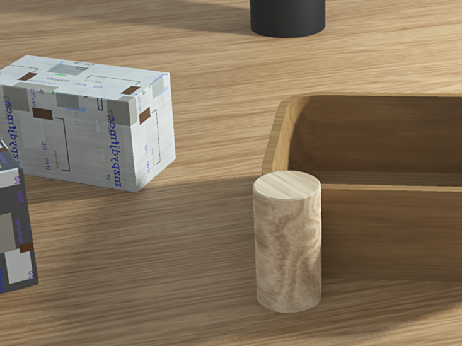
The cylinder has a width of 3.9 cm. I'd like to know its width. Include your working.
Physical span ≈ 3.9 cm (your figure)
No estimate is needed, so the answer is 3.9 cm.
